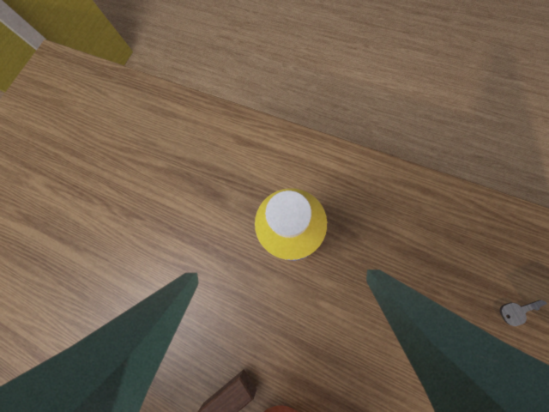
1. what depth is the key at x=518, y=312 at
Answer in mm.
241mm
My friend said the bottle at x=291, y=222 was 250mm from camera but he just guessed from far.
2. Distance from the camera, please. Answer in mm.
153mm
